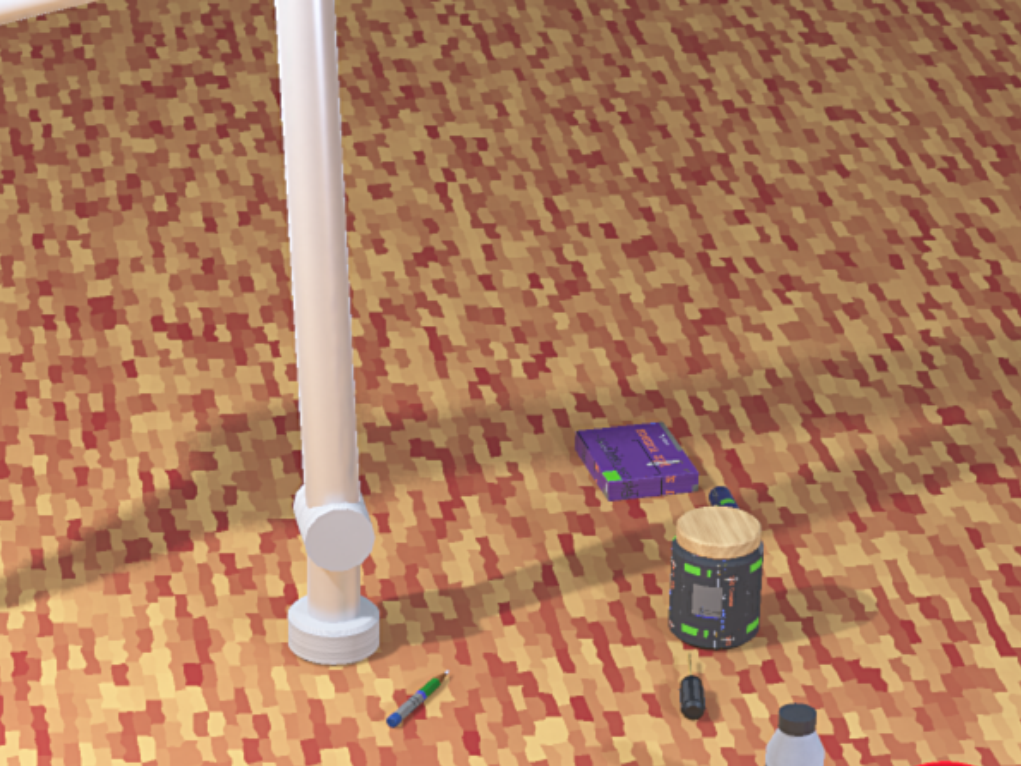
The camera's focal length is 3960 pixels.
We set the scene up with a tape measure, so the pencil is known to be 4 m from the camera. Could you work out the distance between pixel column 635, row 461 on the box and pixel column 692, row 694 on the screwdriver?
approximately 0.51 m
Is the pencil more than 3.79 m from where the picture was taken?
yes
